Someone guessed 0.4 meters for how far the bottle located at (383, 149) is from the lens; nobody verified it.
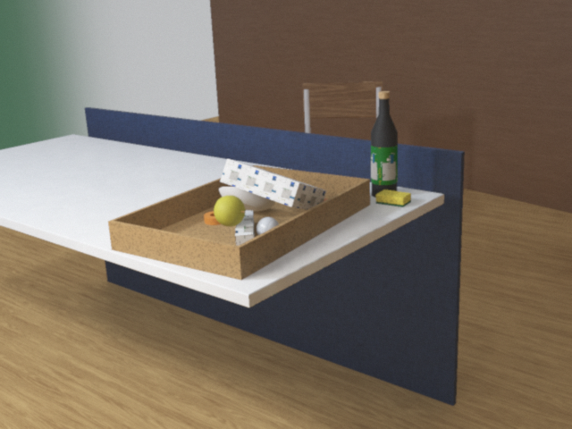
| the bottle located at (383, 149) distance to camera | 2 meters. |
